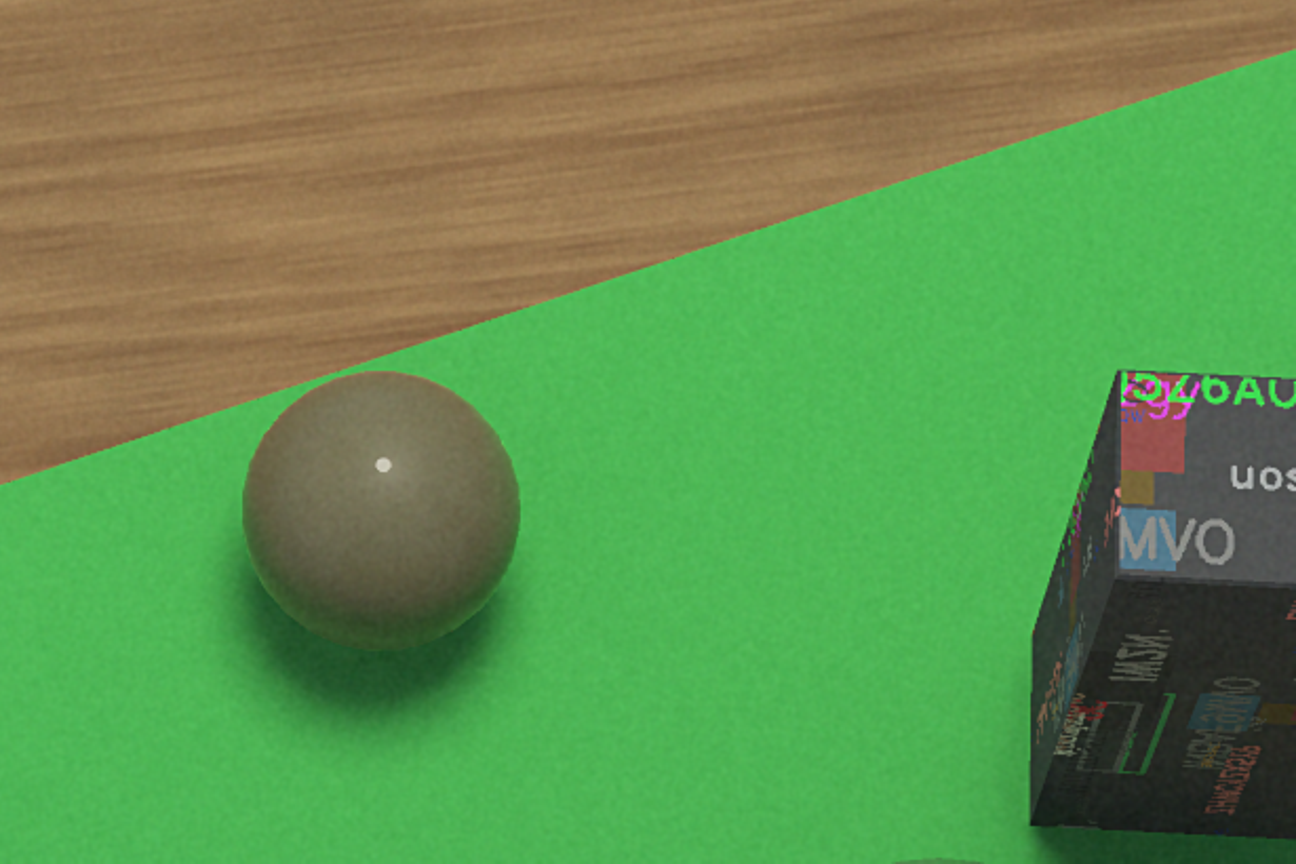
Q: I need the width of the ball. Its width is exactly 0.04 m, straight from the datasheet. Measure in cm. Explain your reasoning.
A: Physical size = 4.0 cm, as given
Answer: 4.0 cm
